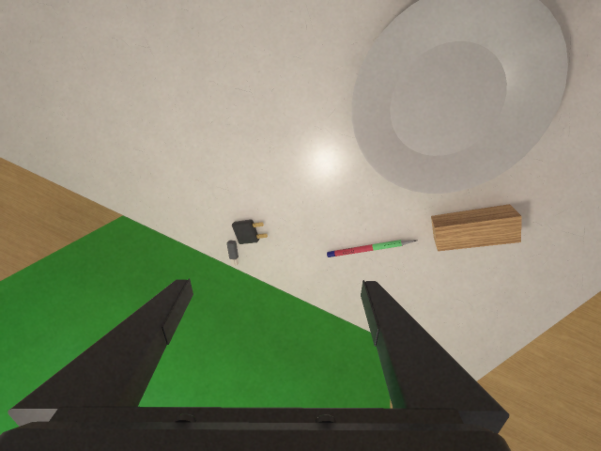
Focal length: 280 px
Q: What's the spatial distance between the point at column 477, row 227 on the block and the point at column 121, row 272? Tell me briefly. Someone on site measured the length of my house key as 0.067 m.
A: Roughly 0.919 m in a straight line.
